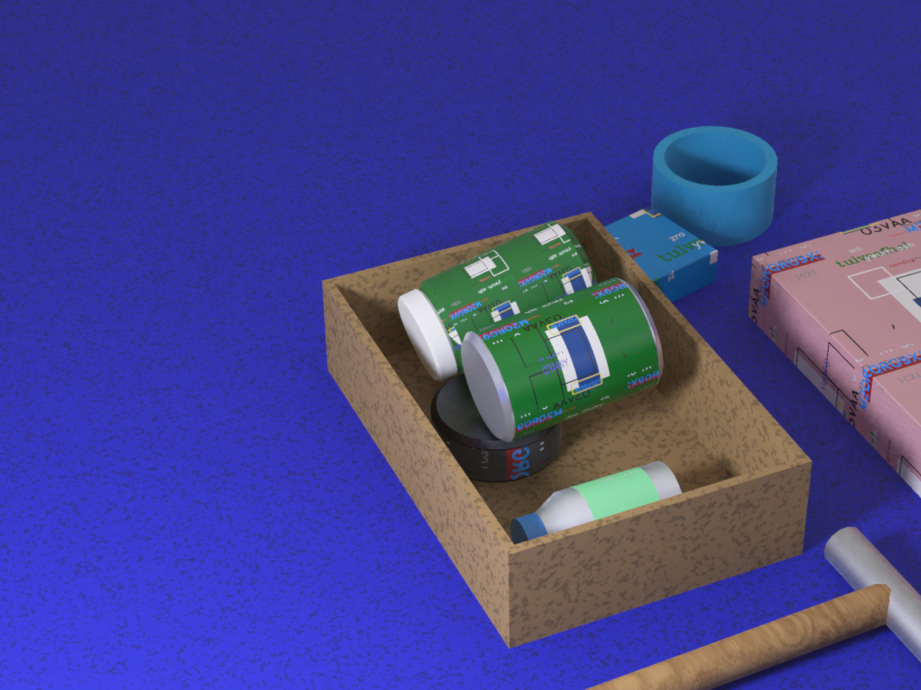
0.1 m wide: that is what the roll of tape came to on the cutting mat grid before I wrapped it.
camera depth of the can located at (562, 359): 1.5 m.
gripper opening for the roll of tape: 0.1 m.
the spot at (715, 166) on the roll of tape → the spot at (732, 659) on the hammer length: 0.6 m.
